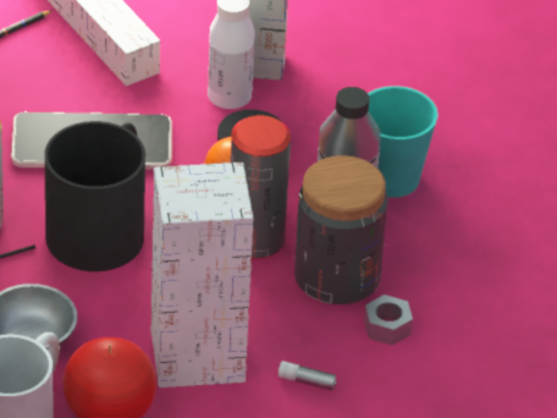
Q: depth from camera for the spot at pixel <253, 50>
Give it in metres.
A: Seen from the camera, the spot at pixel <253, 50> lies at a depth of 3.04 m.
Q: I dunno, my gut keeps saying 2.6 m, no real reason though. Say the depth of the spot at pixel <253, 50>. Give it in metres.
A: Measured from the camera, the spot at pixel <253, 50> is 3.04 m away.
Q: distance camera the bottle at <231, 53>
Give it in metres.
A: The bottle at <231, 53> has a depth from the camera of 3.02 m.
